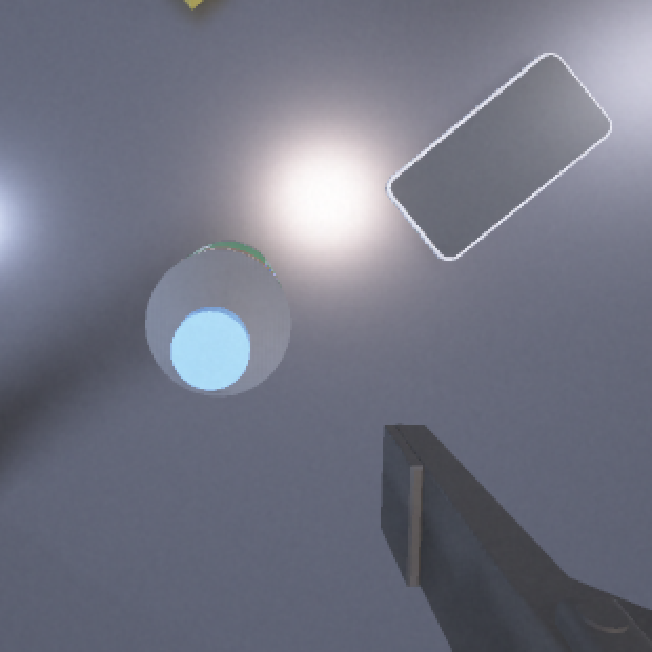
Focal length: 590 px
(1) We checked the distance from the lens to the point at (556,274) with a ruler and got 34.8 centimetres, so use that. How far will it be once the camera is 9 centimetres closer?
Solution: 25.8 centimetres.
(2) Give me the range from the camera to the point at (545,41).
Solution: Approximately 32.4 centimetres.
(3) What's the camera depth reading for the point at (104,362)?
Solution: Approximately 32.4 centimetres.
